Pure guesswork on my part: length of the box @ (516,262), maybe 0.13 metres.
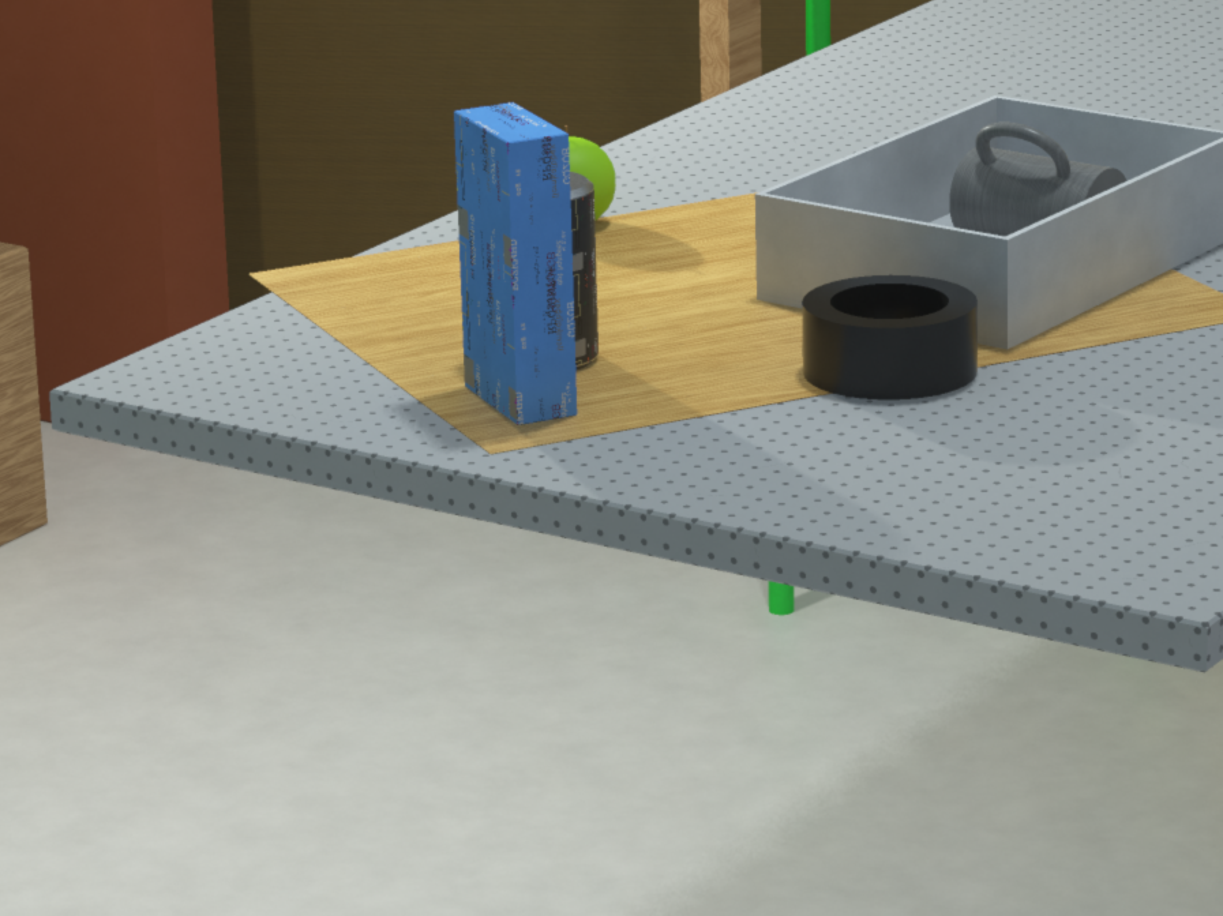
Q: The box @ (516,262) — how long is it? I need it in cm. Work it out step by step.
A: Distance ≈ 269.4 cm
Endpoints: (510, 102), (522, 424)
Apparent span = √((522 − 510)² + (424 − 102)²) = 322 px
Focal length ≈ 4270 px
True span = distance × apparent span ÷ focal length = 269.4 × 322 ÷ 4270 = 20.3 cm
